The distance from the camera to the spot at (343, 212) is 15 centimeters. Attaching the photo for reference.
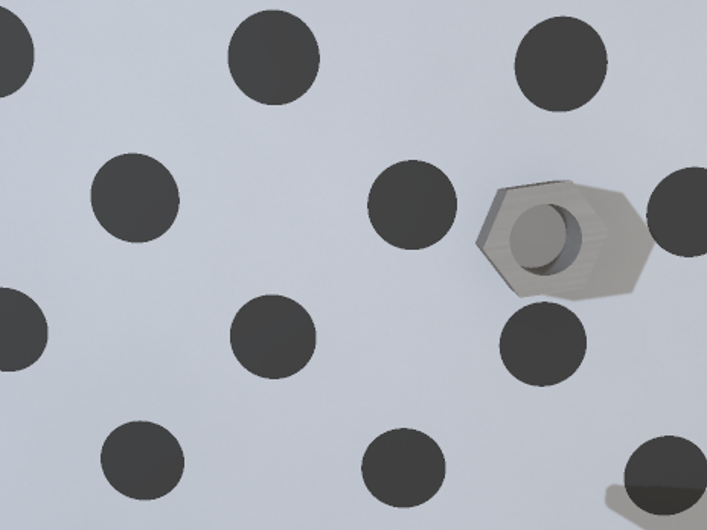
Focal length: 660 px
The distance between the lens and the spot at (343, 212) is 15 centimeters.
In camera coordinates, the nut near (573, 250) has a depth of 14.1 centimeters.
